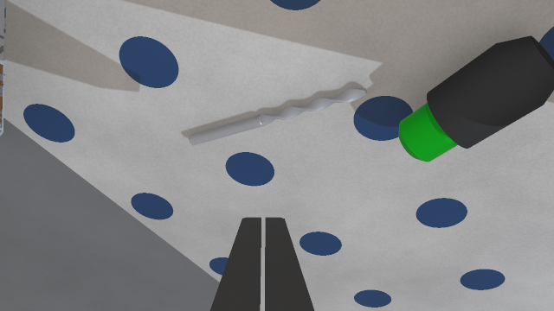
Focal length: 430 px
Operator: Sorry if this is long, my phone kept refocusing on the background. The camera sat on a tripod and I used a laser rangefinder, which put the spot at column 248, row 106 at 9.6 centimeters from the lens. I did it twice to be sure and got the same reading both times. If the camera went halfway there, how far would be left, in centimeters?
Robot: It works out to 4.8 centimeters.
